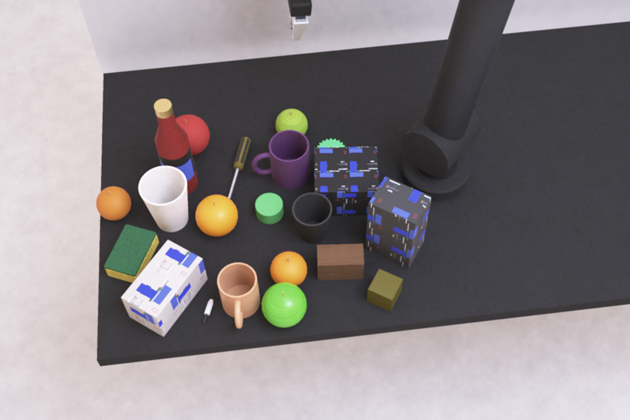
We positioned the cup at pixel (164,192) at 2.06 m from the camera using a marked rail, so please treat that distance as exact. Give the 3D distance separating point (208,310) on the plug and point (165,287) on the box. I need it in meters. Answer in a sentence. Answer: The vector from point (208,310) on the plug to point (165,287) on the box has a length of 0.12 m.
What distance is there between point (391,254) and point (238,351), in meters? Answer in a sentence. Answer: The direct distance between point (391,254) and point (238,351) works out to 1.25 m.
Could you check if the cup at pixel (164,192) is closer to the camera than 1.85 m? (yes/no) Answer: no
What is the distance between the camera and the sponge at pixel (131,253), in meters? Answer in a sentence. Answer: The depth of the sponge at pixel (131,253) is 1.98 m.
